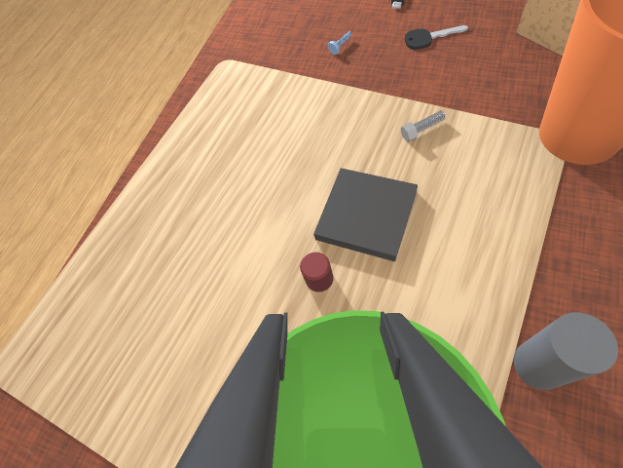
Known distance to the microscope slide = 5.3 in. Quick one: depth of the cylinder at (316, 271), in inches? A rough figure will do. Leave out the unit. 10
